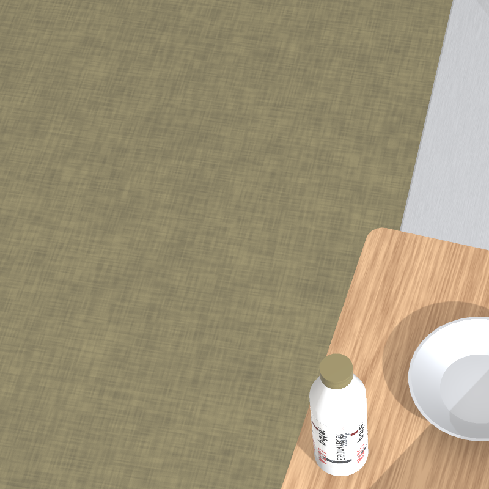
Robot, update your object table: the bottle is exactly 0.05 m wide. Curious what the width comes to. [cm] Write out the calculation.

Physical size ≈ 5.0 cm (as stated)
So the width is 5.0 cm.
